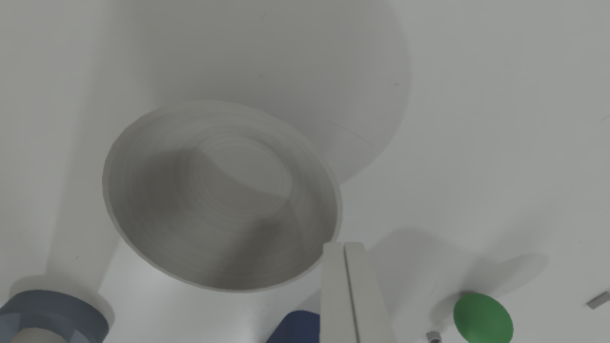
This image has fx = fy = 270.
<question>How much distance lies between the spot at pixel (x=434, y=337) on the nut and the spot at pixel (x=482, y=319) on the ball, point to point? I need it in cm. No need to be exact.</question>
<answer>Roughly 7 centimetres.</answer>
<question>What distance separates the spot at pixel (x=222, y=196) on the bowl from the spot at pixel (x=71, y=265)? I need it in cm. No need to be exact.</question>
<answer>Roughly 16 centimetres.</answer>
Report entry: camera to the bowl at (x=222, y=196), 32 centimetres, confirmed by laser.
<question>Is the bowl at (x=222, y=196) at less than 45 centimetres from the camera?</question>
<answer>Yes.</answer>
